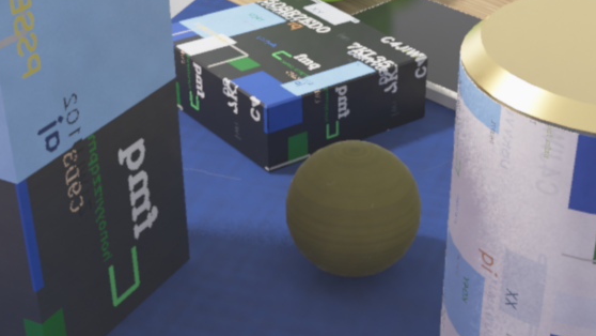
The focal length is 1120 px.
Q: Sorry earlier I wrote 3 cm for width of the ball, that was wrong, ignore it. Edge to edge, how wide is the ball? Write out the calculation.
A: Depth ≈ 34.4 cm
Edge pixels: (305, 161), (400, 256)
Span in the image = √((400 - 305)² + (256 - 161)²) = 134 px
Real span = depth × span in the image / focal length = 34.4 × 134 / 1120 = 4.1 cm
